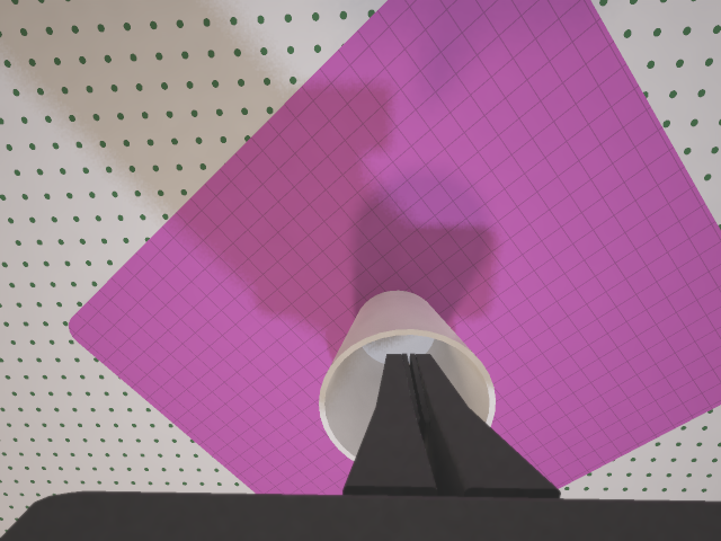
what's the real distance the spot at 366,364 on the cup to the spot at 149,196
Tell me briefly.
roughly 19.3 centimetres

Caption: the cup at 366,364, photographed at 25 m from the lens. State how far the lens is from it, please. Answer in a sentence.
It looks closer to 25.3 centimetres, so I'd double-check that 25 m.

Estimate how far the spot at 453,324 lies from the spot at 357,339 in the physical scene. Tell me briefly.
Approximately 11.1 centimetres.

